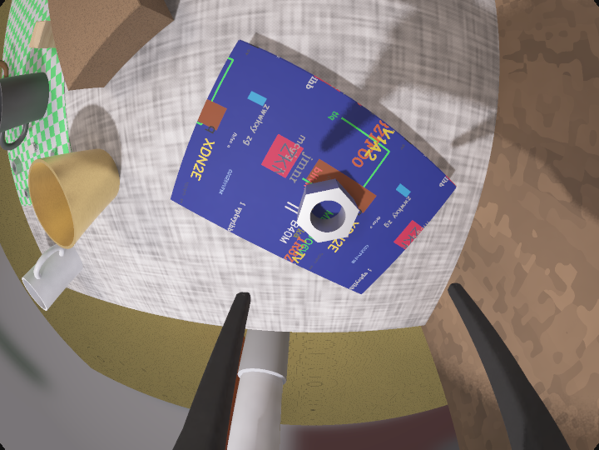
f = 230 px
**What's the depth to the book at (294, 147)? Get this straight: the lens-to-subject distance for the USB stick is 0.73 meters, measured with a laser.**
Maybe 0.155 meters.

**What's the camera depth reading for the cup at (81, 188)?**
Somewhere near 0.132 meters.

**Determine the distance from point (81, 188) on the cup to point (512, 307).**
Looks like 0.39 meters.

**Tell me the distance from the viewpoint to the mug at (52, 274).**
It's about 0.196 meters away.

